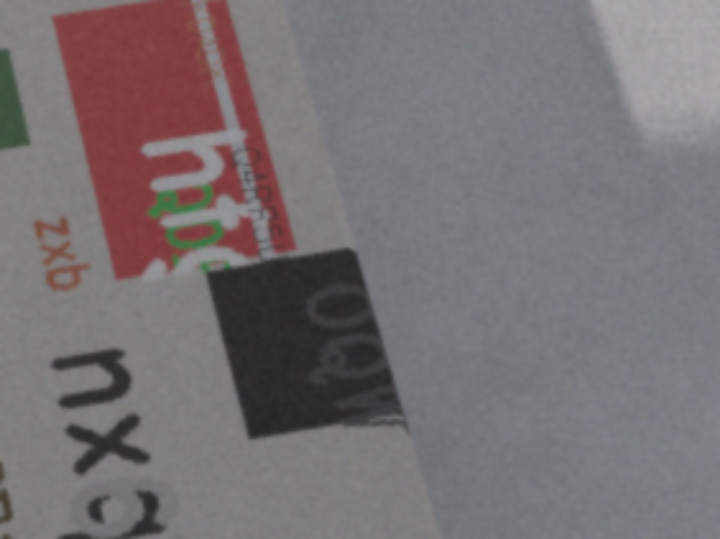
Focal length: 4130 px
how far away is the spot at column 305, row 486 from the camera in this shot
38.9 centimeters

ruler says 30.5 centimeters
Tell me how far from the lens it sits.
30.5 centimeters

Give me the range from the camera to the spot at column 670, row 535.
33.8 centimeters

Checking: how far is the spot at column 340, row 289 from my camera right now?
31.7 centimeters

